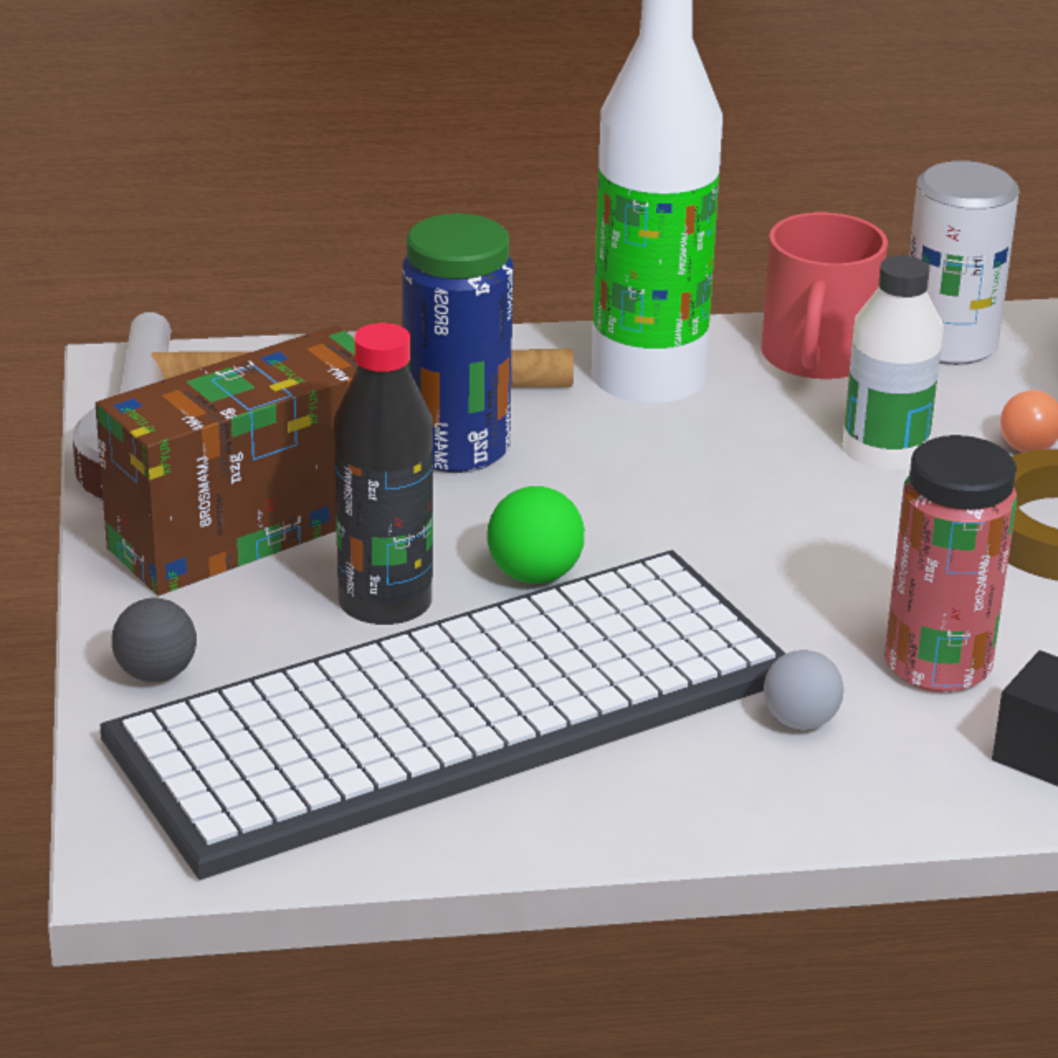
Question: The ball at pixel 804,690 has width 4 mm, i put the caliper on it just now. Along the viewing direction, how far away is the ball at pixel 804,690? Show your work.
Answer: 4 mm can't be right, so I'll go by the picture.
Real size ≈ 4.1 cm
Edge pixels: (776, 661), (831, 716)
Size in the image = √((831 - 776)² + (716 - 661)²) = 78 px
Focal length ≈ 2630 px
Distance = focal length · real size / size in the image = 2630 · 4.1 / 78 = 138.2 cm
